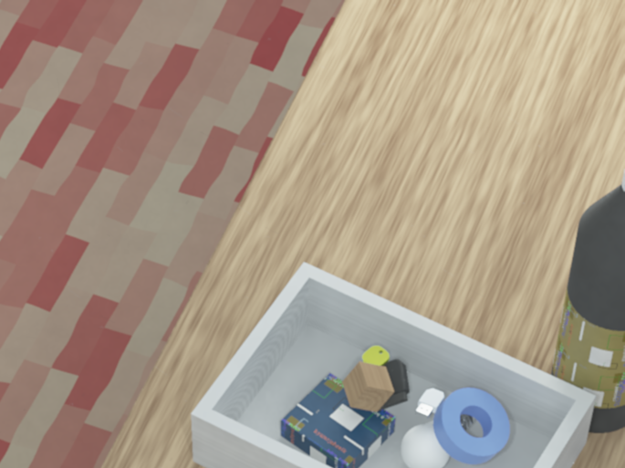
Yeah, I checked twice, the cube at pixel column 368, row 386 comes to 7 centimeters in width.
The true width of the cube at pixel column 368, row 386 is 7 centimeters.
